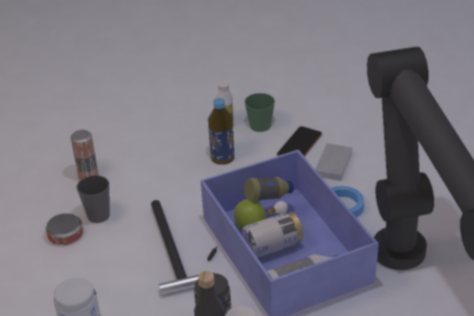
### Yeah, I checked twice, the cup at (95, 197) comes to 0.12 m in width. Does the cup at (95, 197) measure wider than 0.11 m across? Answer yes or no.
Yes

